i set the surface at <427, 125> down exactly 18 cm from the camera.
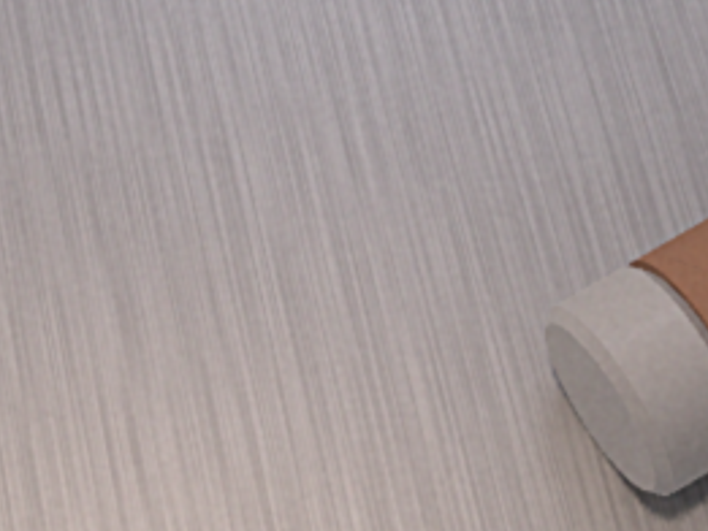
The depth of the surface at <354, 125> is 18 cm.
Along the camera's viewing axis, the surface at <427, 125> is 18 cm out.
